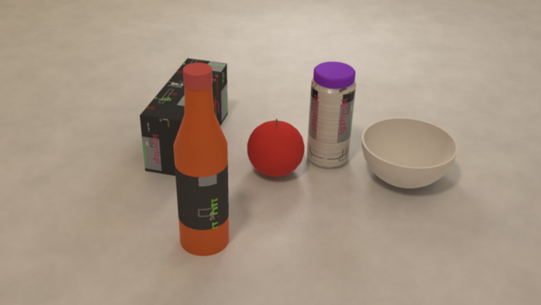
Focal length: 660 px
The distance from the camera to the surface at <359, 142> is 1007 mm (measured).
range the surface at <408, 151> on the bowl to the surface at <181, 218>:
369 mm
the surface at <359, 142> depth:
1007 mm
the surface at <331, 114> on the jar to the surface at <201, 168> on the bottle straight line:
245 mm
